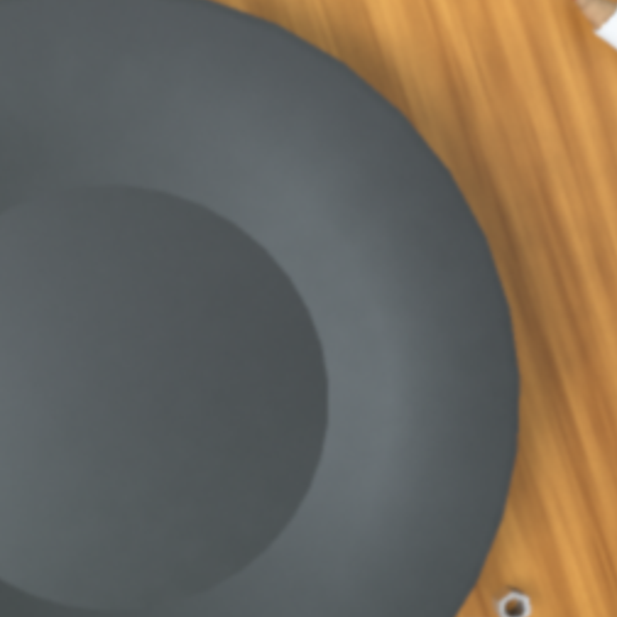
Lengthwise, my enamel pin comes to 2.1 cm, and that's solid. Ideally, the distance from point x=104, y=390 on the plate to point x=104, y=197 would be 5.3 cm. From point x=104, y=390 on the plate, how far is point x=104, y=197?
~5.9 cm

